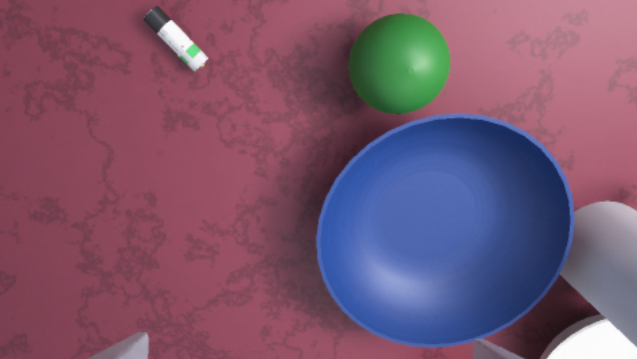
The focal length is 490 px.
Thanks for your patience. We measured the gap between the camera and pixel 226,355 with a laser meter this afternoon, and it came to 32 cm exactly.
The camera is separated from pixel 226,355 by 32 cm.
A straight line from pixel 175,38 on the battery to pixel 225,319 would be 17.6 cm long.
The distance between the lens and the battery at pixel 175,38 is 24.1 cm.
